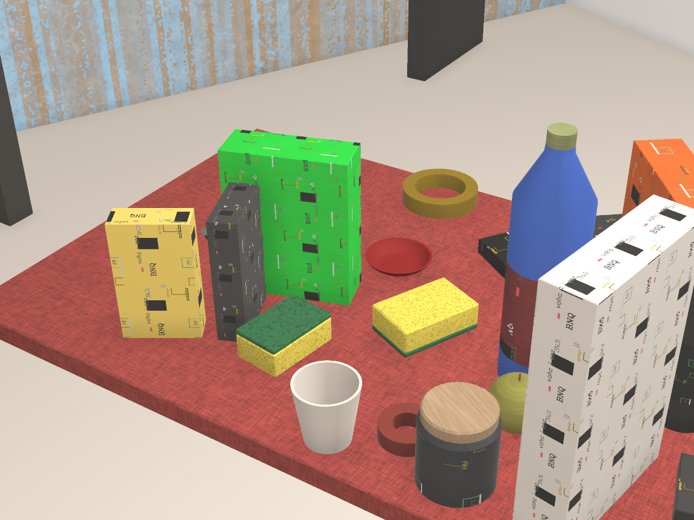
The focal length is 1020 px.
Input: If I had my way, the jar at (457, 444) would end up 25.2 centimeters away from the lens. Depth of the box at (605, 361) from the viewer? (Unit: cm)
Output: 84.6
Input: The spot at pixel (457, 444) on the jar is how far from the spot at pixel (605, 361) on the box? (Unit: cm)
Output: 18.2
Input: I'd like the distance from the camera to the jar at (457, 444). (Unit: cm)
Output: 95.9
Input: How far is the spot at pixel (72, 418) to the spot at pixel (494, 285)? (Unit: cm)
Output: 142
